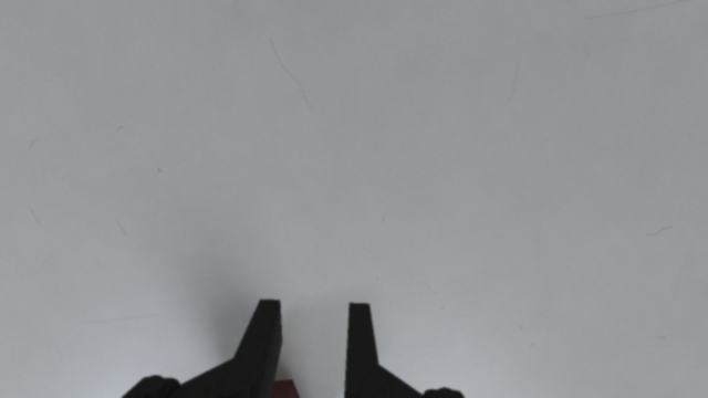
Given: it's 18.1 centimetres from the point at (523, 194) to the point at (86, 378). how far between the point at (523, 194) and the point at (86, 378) 18.1 centimetres
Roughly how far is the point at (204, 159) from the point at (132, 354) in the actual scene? Approximately 9.2 centimetres
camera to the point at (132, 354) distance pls Approximately 18.5 centimetres
